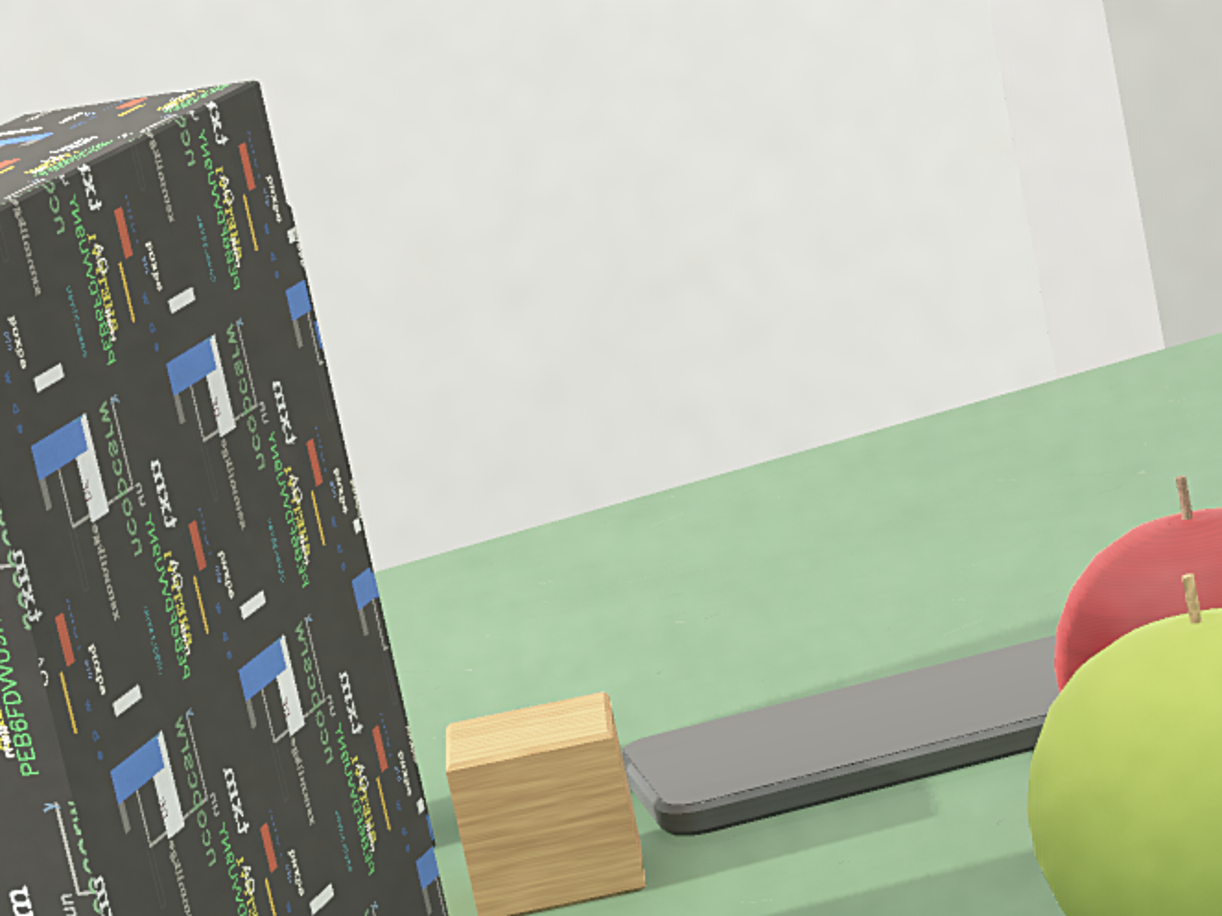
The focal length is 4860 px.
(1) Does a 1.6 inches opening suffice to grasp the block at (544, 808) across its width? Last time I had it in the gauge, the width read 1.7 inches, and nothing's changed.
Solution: Nope.
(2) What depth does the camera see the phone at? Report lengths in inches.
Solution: 50.5
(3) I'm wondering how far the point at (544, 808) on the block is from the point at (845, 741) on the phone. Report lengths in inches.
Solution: 4.1
